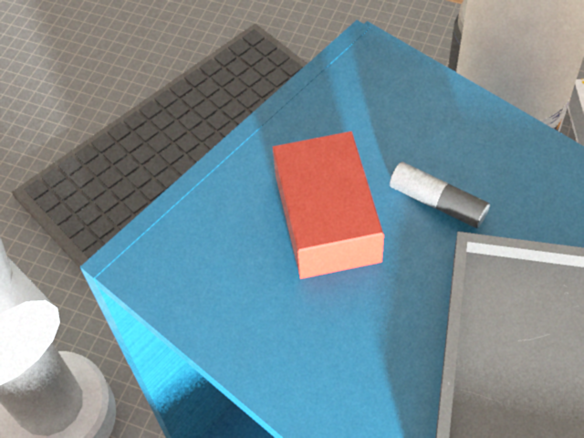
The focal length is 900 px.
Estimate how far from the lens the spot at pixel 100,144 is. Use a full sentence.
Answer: The depth at the spot at pixel 100,144 is 85 centimeters.
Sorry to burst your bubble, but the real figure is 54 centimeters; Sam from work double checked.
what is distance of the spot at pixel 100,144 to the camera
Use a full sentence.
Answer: In camera coordinates, the spot at pixel 100,144 has a depth of 54 centimeters.
